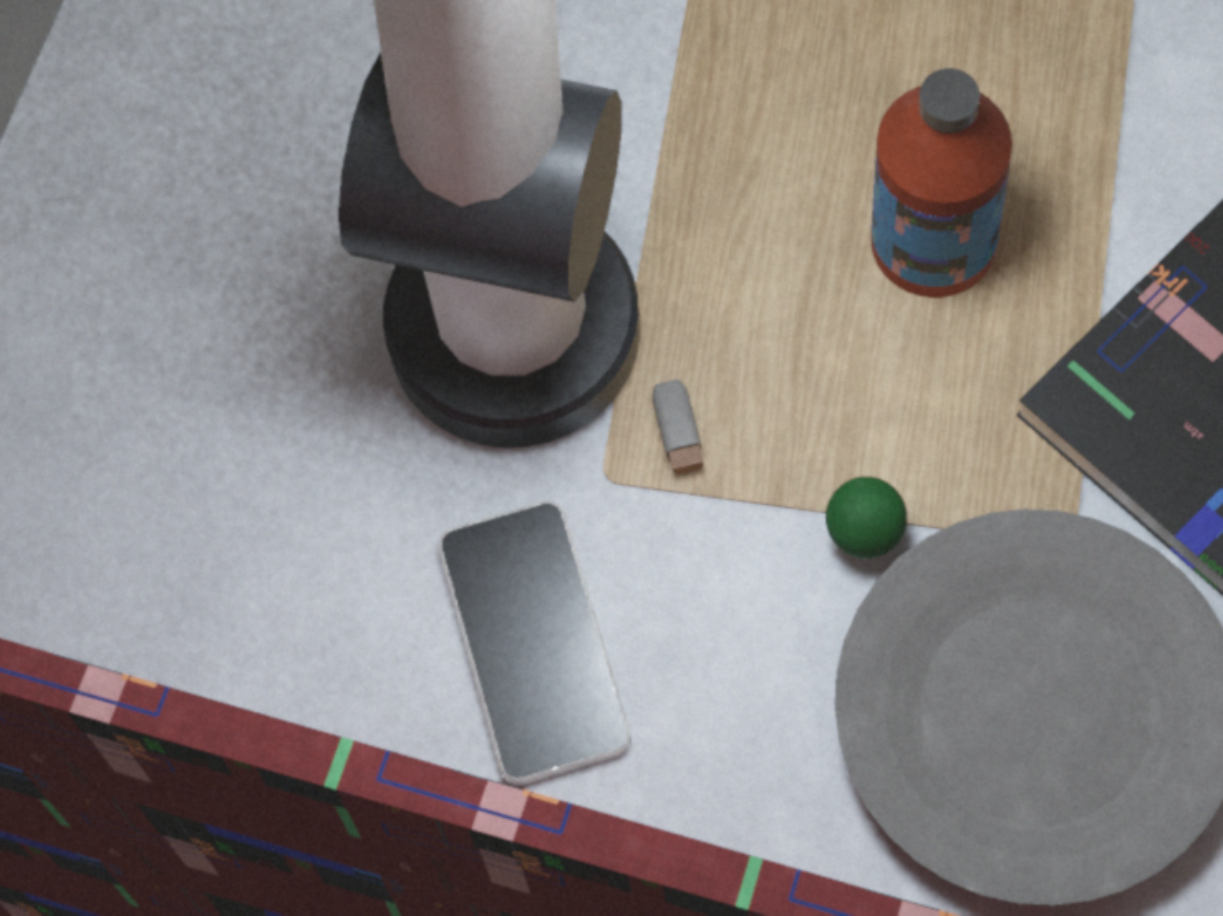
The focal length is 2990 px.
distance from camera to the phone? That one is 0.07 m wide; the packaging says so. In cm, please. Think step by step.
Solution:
Real size = 7.0 cm, as given
Edge pixels: (470, 661), (597, 624)
Size in the image = √((597 - 470)² + (661 - 624)²) = 132 px
Depth = focal length × real size / size in the image = 2990 × 7.0 / 132 = 158.6 cm
